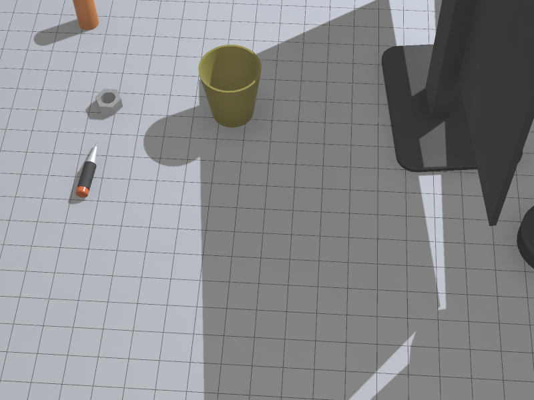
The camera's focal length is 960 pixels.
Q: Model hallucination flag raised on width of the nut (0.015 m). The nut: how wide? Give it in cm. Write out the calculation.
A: Depth ≈ 133.9 cm
Endpoints: (98, 106), (120, 96)
Size in the image = √((120 − 98)² + (106 − 96)²) = 24 px
Physical size = depth × size in the image / focal length = 133.9 × 24 / 960 = 3.3 cm
